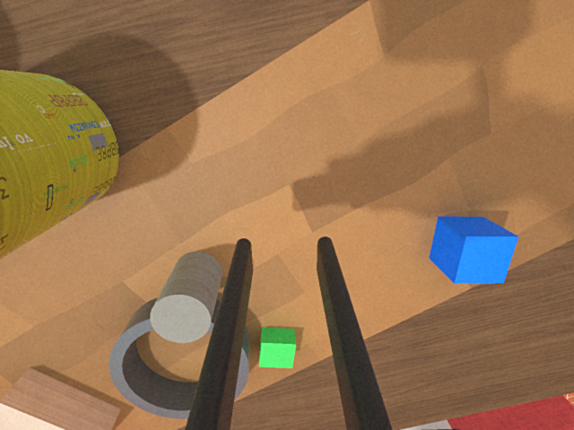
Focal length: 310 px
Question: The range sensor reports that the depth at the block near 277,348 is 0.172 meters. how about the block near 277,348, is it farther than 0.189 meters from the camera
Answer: No

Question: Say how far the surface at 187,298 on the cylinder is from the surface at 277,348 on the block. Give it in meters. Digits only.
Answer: 0.069

